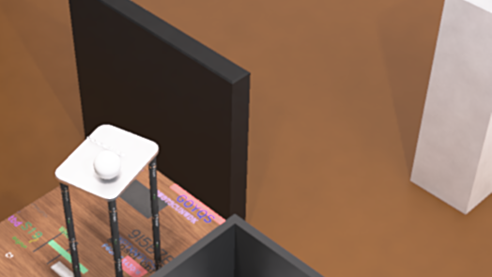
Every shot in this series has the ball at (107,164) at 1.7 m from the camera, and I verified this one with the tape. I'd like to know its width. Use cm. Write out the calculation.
Depth = 170.0 cm (from the question)
Endpoints: (93, 165), (120, 165)
Size in the image = 120 − 93 = 27 px
Focal length ≈ 990 px
Physical size = depth × size in the image / focal length = 170.0 × 27 / 990 = 4.6 cm
